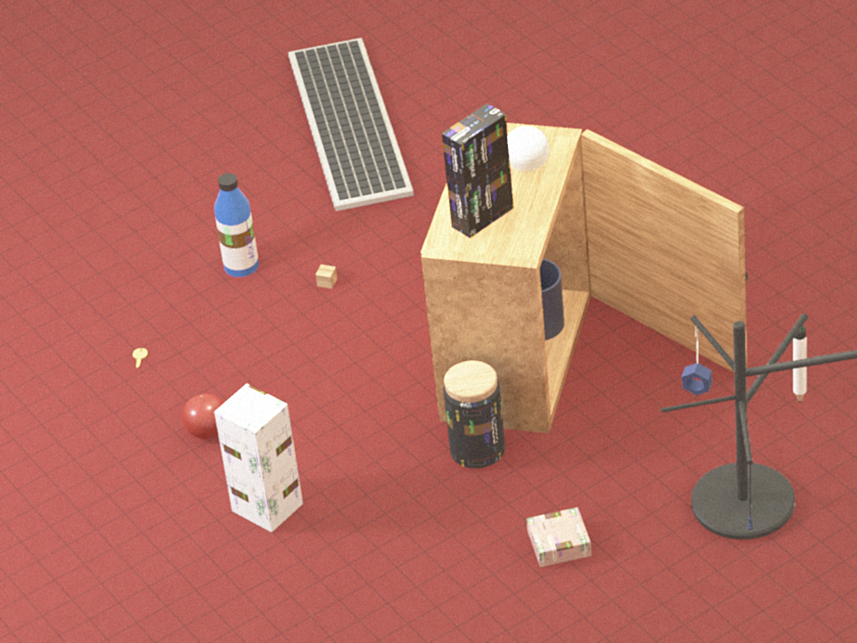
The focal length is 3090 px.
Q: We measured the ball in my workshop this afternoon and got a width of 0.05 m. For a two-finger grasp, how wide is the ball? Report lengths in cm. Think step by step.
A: Actual span = 5.0 cm, as given
No estimate is needed, so the answer is 5.0 cm.
